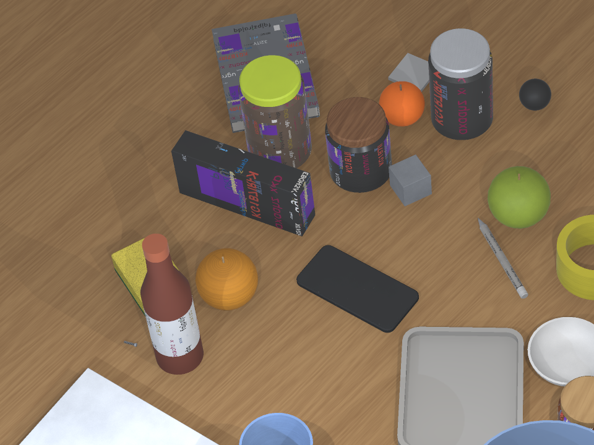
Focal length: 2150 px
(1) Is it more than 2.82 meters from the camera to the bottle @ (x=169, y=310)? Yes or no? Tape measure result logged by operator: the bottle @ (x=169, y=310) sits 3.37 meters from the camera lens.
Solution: yes
